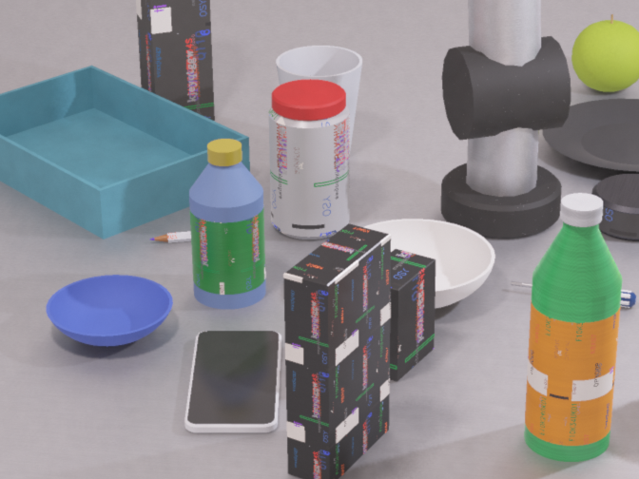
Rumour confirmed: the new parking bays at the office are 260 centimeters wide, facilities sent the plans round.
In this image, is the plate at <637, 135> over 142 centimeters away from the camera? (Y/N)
Y.
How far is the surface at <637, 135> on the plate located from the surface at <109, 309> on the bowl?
64 centimeters.
